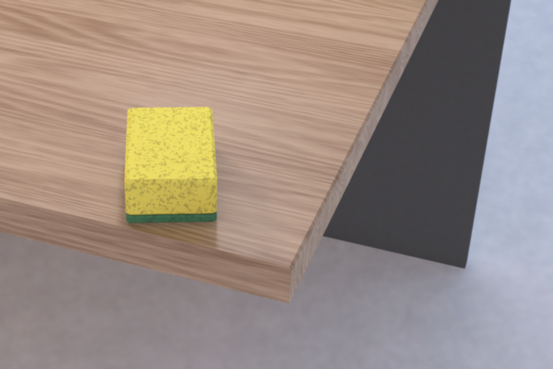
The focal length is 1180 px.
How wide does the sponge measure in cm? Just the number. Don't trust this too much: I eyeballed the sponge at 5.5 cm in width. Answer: 5.9
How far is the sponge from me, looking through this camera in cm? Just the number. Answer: 76.8
